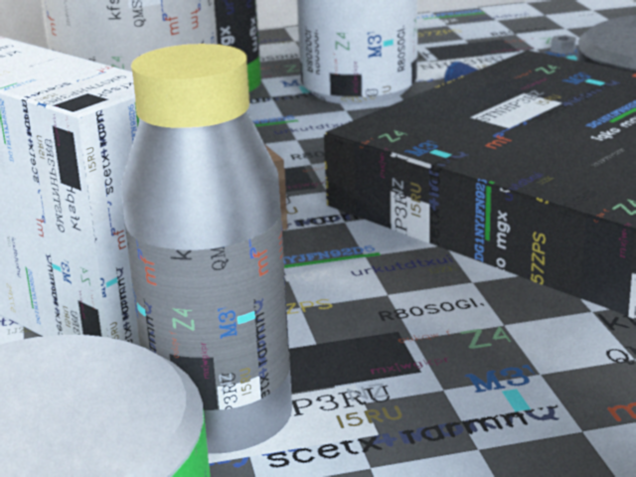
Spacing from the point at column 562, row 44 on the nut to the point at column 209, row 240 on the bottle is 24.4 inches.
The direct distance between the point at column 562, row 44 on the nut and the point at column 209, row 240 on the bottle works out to 24.4 inches.
